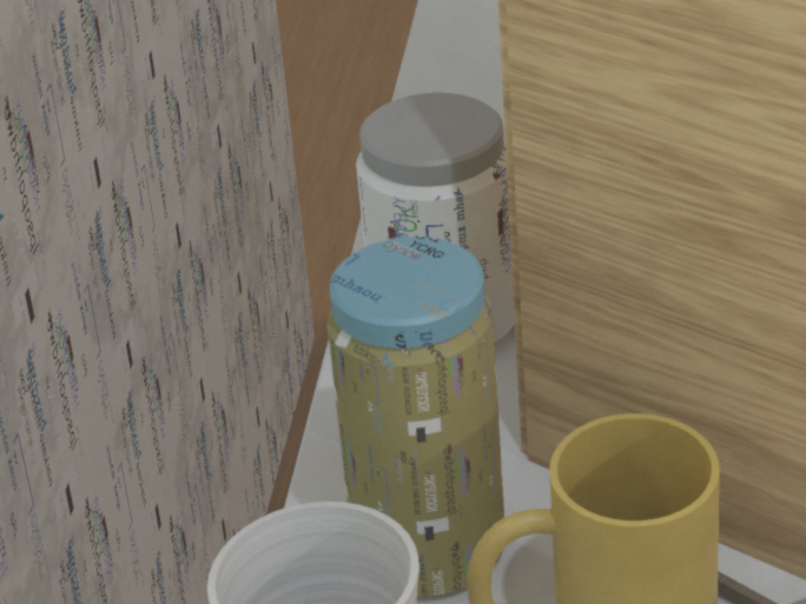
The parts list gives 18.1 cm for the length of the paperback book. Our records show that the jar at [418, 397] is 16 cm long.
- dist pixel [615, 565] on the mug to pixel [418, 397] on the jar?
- 10.9 cm
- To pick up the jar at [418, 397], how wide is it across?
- 6.8 cm
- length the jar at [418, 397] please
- 16 cm
